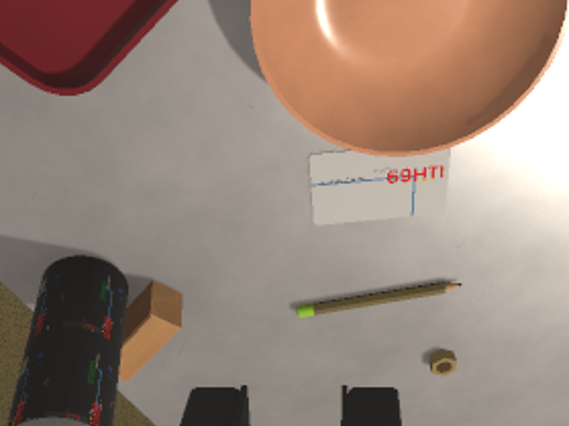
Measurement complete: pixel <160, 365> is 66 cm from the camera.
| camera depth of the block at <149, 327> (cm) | 57.2 |
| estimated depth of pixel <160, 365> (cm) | 66 |
